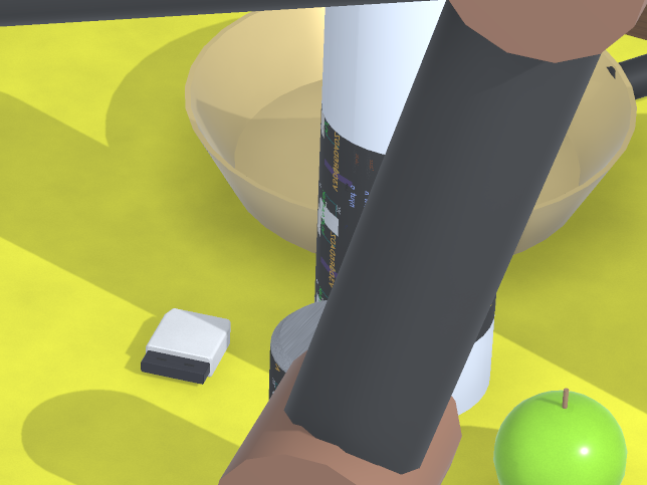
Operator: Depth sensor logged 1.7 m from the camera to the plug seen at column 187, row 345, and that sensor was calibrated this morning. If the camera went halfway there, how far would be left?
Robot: 0.85 m.
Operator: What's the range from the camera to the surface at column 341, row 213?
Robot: 1.62 m.
